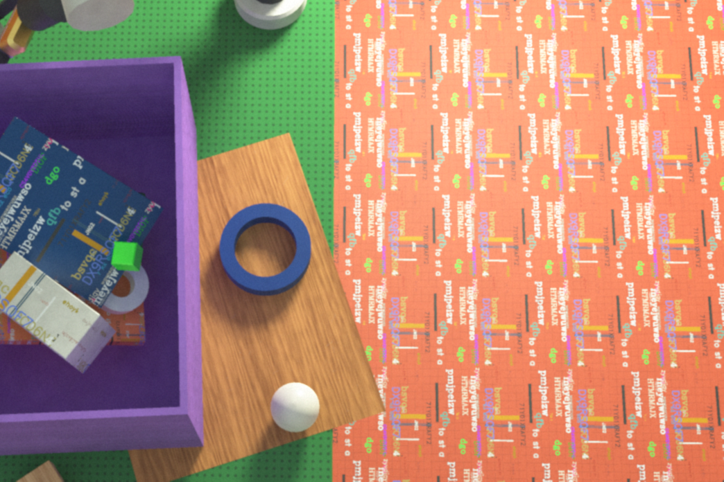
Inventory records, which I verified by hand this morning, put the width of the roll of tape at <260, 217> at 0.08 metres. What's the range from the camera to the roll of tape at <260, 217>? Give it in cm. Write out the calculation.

True size = 8.0 cm (given)
Edge pixels: (220, 249), (311, 249)
Size in pixels = 311 - 220 = 91 px
Focal length: about 1360 px
Distance = focal length * true size / size in pixels = 1360 * 8.0 / 91 = 119.6 cm
